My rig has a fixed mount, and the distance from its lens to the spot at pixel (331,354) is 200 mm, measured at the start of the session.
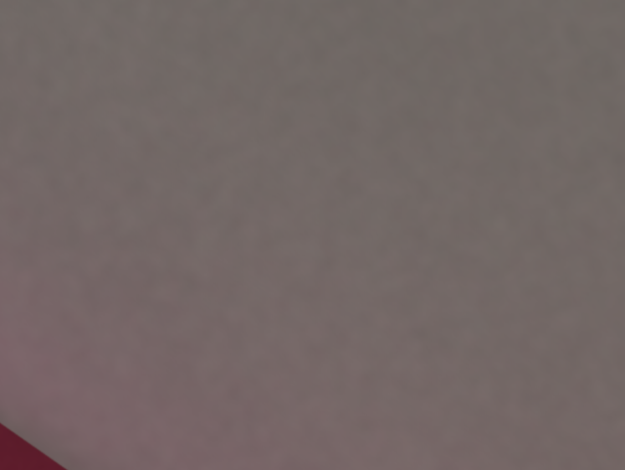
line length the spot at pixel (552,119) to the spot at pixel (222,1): 36 mm
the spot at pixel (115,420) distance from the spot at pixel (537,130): 129 mm
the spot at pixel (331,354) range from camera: 200 mm
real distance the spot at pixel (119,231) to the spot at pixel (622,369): 74 mm
